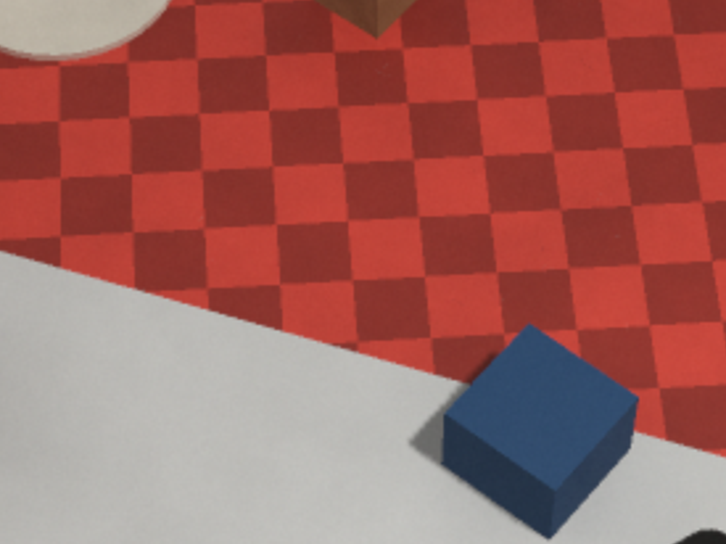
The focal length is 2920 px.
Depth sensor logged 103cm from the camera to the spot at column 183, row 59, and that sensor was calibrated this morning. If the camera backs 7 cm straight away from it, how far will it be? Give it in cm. 110
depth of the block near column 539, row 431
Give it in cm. 90.9
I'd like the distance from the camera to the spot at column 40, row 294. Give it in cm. 97.5
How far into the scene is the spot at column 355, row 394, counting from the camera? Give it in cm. 95.4
